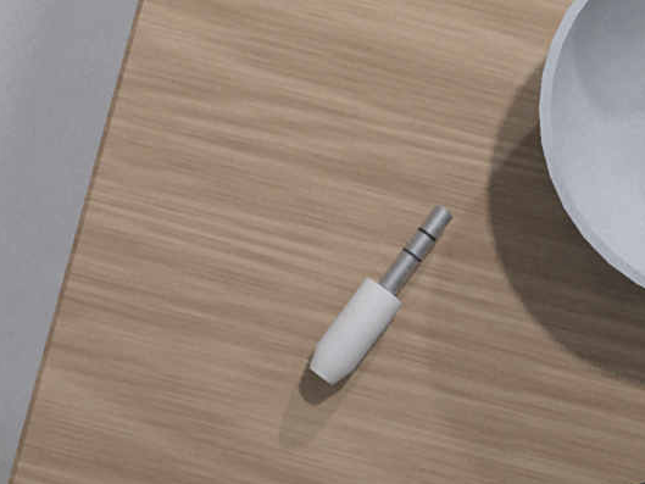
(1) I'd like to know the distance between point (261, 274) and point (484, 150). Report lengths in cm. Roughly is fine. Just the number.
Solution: 8
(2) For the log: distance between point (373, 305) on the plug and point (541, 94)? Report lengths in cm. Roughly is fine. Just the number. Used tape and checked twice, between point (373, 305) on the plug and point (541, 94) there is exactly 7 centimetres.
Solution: 7
